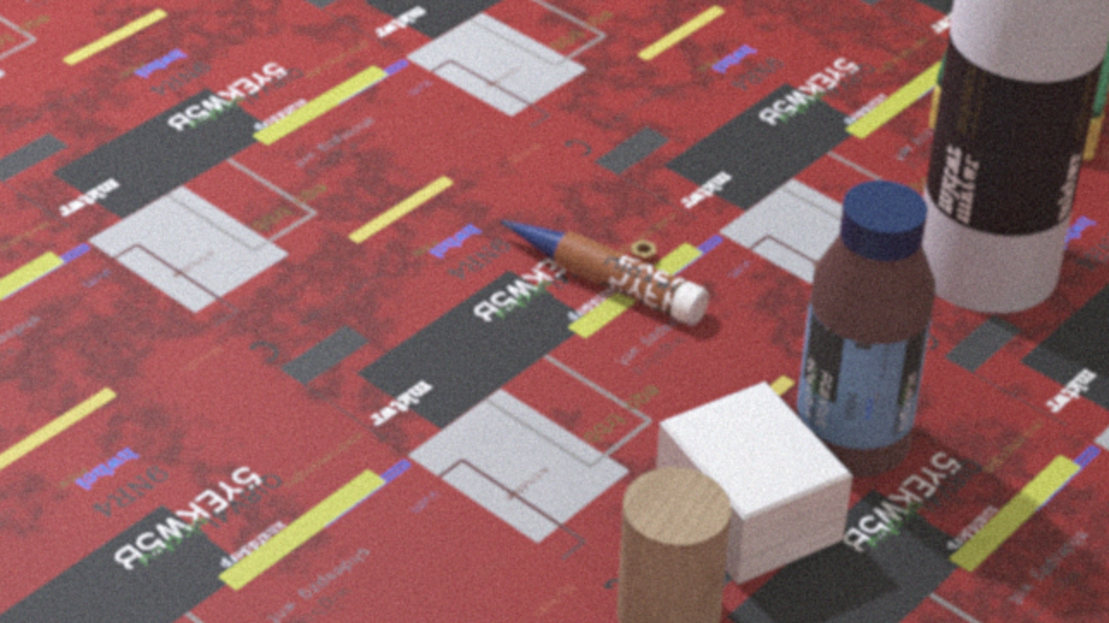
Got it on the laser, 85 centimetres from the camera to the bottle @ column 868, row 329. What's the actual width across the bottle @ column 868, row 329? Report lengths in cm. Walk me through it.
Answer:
Distance = 85.0 cm (from the question)
Edges: (808, 318), (927, 337)
Size in the image = √((927 - 808)² + (337 - 318)²) = 121 px
Focal length ≈ 2360 px
Real size = distance × size in the image / focal length = 85.0 × 121 / 2360 = 4.4 cm
